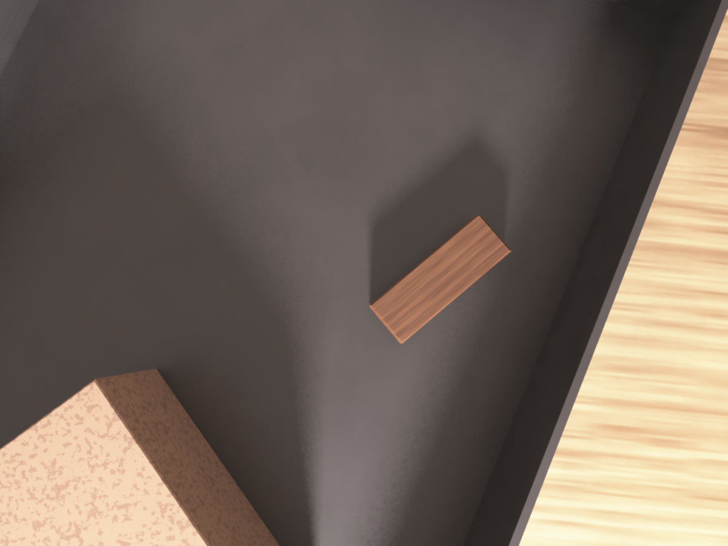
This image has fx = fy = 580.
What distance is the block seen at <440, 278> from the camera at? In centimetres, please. 34 cm
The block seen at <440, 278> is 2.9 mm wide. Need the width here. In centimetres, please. That 2.9 mm doesn't fit this picture. I'd estimate 2.9 cm.
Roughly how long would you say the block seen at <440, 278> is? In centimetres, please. 8.5 cm
